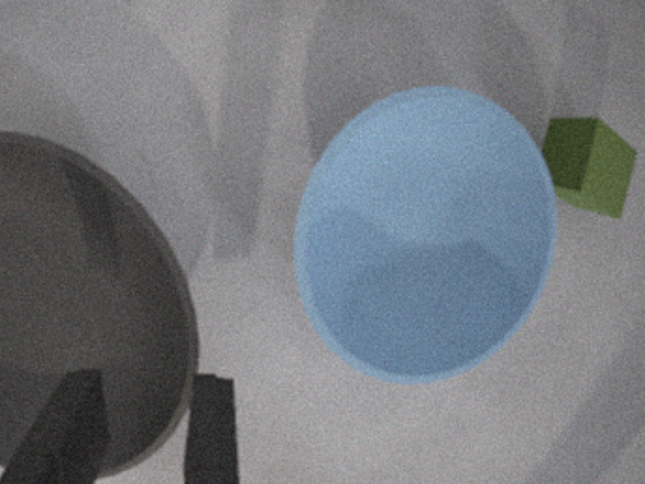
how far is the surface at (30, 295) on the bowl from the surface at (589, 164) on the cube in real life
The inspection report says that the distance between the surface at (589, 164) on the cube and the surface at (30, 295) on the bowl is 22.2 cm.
The stated value is 22.2 cm.
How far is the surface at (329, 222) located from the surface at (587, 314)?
It comes to 15.9 cm.
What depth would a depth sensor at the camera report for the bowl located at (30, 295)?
The depth is 13.1 cm.
